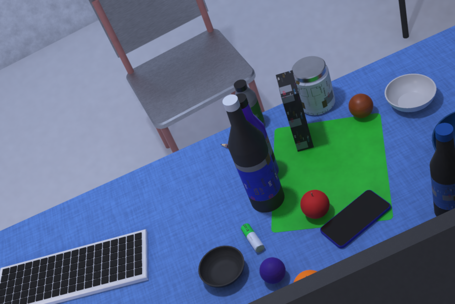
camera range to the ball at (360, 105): 149.3 cm
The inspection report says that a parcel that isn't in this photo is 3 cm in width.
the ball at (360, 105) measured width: 5.5 cm
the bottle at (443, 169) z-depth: 117.8 cm
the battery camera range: 136.1 cm
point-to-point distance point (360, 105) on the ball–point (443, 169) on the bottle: 35.4 cm
